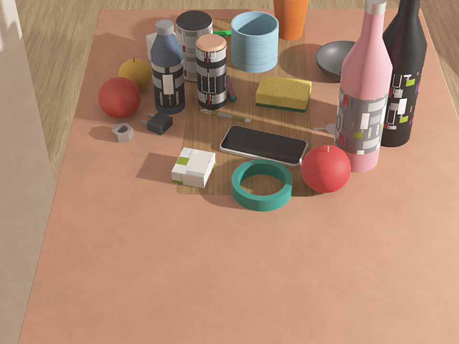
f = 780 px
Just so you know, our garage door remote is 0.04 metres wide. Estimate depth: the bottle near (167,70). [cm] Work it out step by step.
Physical size ≈ 5.4 cm
Endpoints: (152, 68), (183, 66)
Size in the image = sqrt((183 - 152)^2 + (68 - 66)^2) = 31 px
Depth = focal length * physical size / size in the image = 780 * 5.4 / 31 = 135.9 cm
